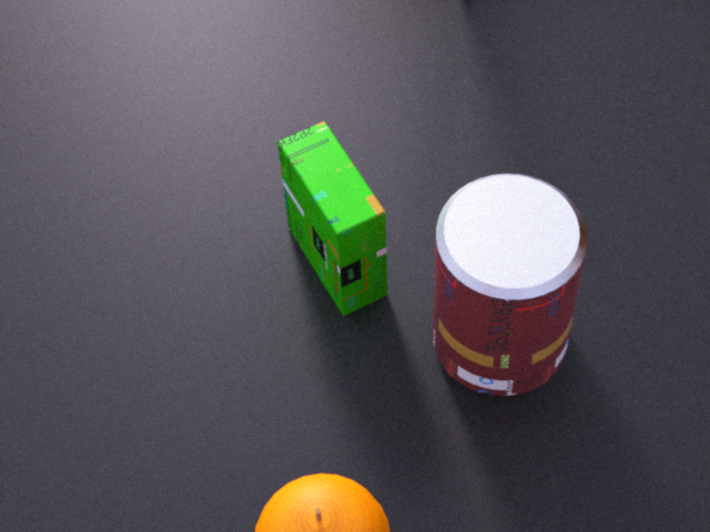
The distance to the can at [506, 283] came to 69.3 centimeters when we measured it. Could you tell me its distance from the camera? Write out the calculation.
Distance ≈ 69.3 cm, as given
There's nothing to calculate: the depth is 69.3 cm.
